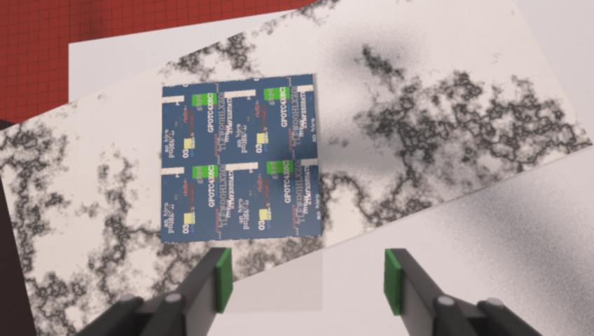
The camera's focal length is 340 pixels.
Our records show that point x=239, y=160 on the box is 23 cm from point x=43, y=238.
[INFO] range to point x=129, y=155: 36 cm
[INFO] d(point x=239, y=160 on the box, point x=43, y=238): 23 cm
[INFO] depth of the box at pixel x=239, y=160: 32 cm
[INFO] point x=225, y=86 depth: 33 cm
